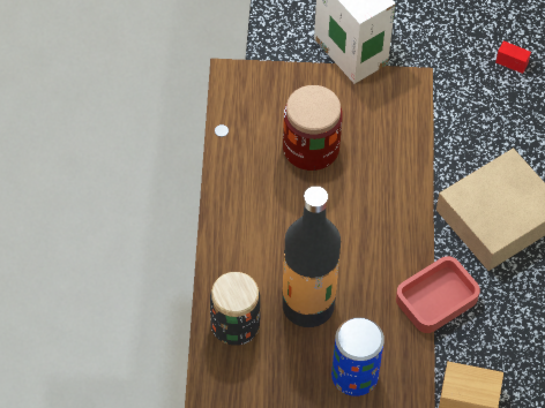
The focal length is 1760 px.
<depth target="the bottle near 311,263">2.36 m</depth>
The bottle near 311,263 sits 2.36 m from the camera.
